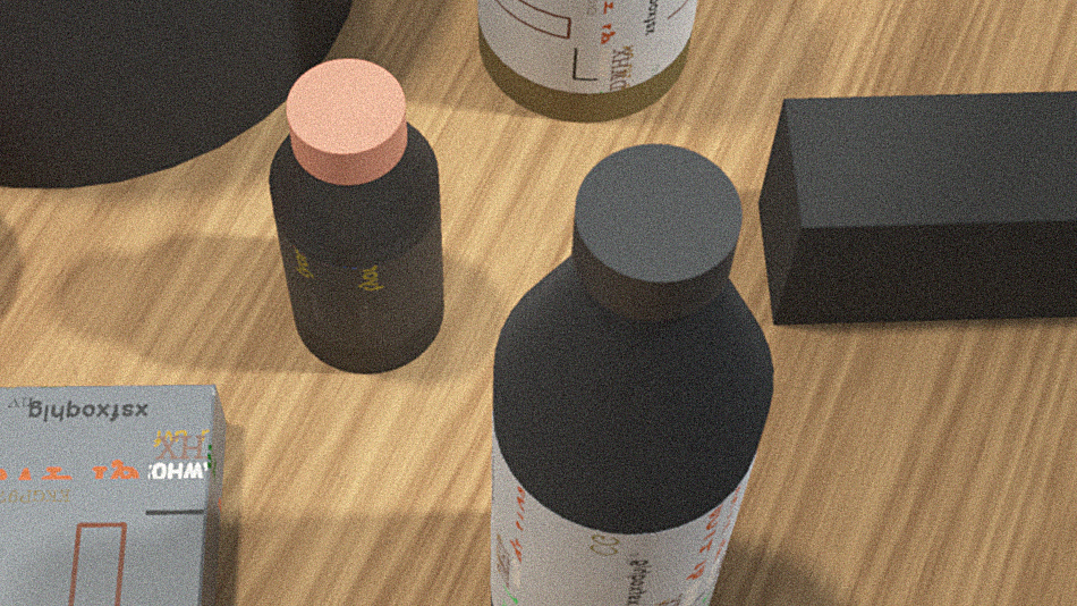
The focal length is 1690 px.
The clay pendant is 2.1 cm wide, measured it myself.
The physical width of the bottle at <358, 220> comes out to 4.4 cm.
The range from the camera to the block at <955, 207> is 46.7 cm.
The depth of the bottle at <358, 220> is 44 cm.
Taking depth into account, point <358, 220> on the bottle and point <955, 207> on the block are 16.5 cm apart.
